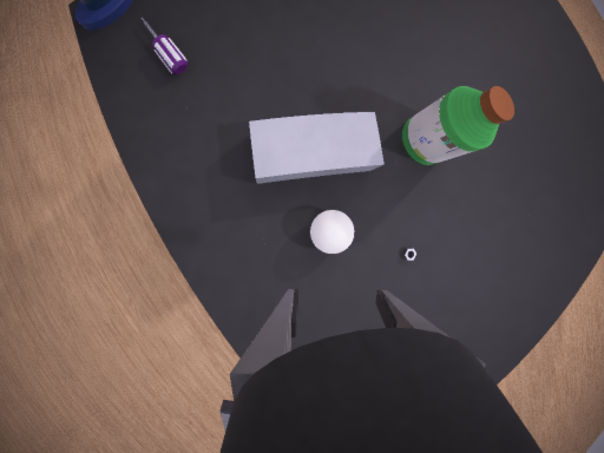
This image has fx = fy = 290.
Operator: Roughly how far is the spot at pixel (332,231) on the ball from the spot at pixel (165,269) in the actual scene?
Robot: 93.3 centimetres
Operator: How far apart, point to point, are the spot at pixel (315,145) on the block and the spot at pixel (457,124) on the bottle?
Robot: 13 centimetres
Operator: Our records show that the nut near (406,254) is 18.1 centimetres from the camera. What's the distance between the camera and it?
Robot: 18.1 centimetres
